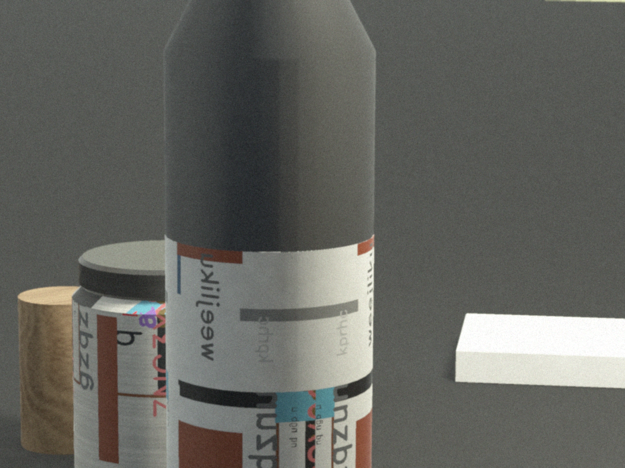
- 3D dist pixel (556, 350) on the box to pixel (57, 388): 32.4 cm
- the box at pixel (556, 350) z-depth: 116.4 cm
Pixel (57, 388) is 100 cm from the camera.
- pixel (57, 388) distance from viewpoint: 100 cm
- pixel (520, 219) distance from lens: 174.1 cm
